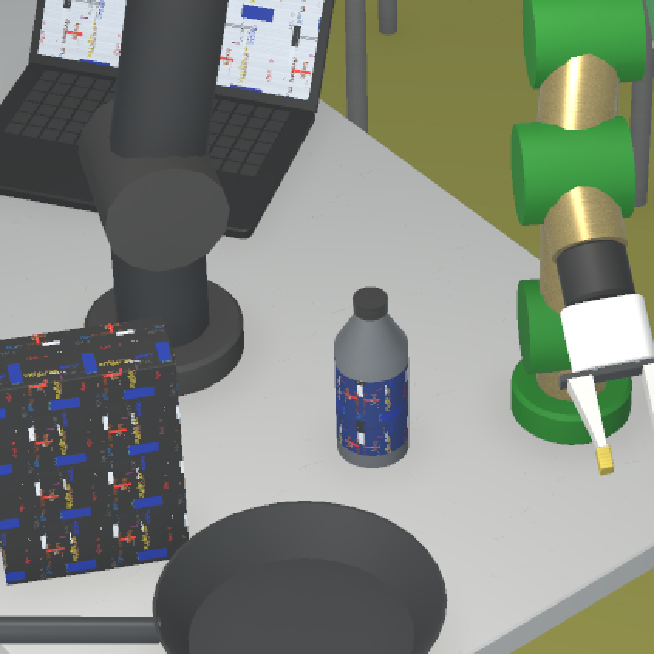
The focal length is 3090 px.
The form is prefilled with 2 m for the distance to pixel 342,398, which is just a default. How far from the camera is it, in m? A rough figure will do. The distance from the camera to pixel 342,398 is 2.7 m.
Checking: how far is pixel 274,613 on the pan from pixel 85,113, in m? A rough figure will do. The vector from pixel 274,613 on the pan to pixel 85,113 has a length of 0.7 m.
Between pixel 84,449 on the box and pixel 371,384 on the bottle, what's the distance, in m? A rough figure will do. The direct distance between pixel 84,449 on the box and pixel 371,384 on the bottle works out to 0.3 m.
